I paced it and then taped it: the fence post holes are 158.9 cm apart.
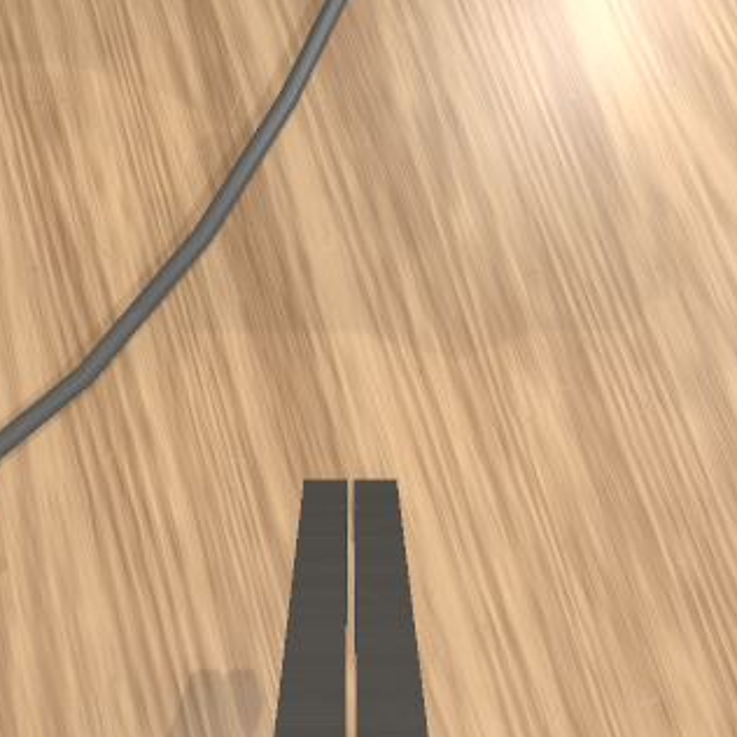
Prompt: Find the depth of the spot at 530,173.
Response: around 17.3 cm

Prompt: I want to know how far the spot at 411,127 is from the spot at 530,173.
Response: around 3.5 cm

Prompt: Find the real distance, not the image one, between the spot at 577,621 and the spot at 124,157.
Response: around 16.4 cm

